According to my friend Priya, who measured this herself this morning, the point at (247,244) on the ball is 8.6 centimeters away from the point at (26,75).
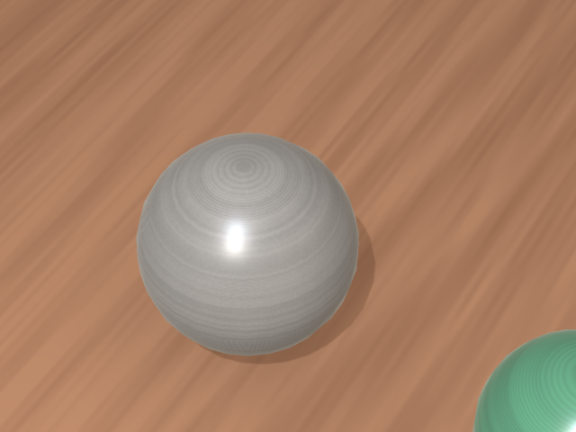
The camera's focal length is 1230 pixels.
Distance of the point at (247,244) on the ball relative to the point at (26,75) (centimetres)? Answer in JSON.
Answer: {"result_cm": 8.6}
